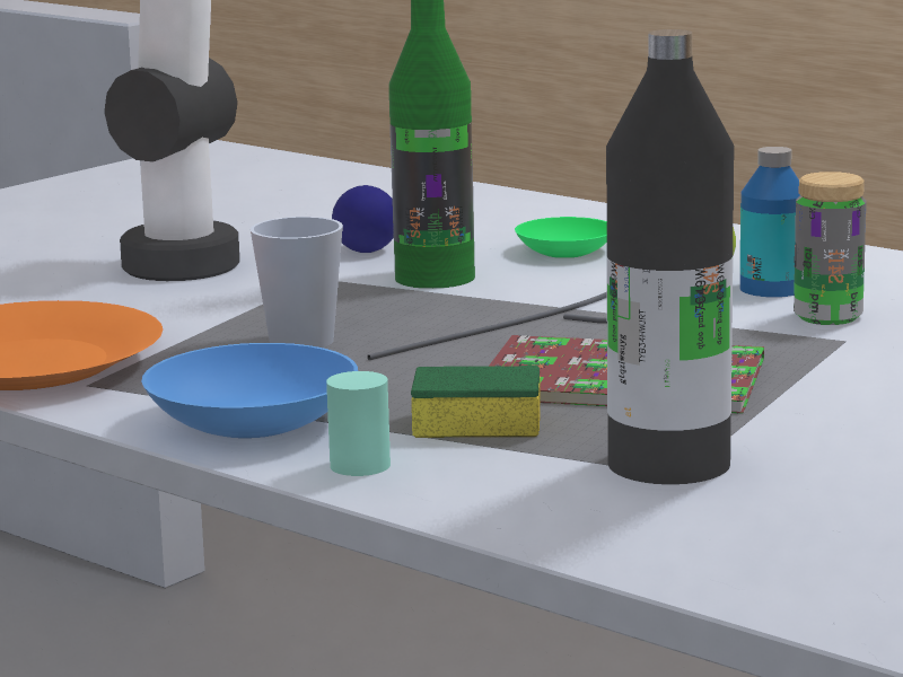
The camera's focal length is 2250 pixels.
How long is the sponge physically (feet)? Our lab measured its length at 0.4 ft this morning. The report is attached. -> 0.4 ft
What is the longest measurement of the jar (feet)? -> ~0.5 ft
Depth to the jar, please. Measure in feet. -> ~8 ft
